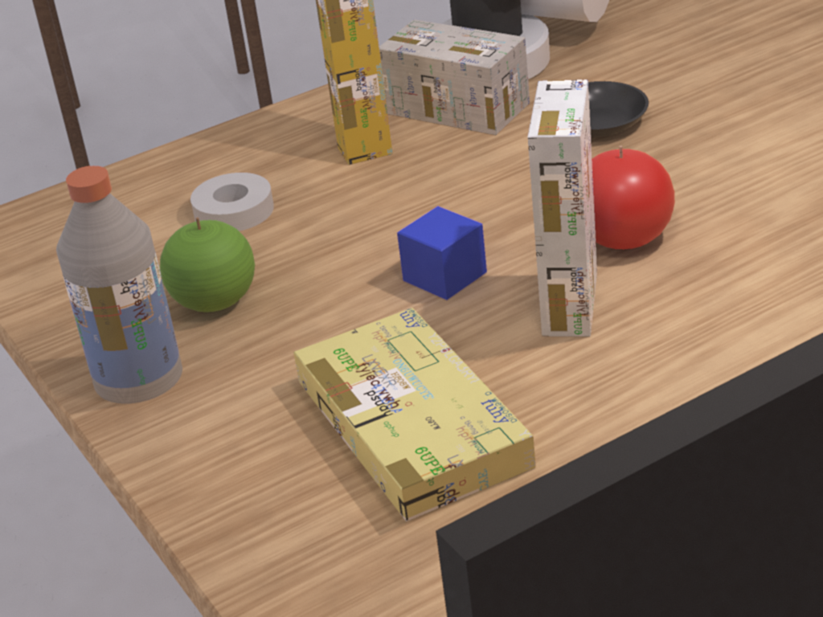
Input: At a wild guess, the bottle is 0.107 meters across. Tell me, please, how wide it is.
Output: The width of the bottle is 0.068 meters.
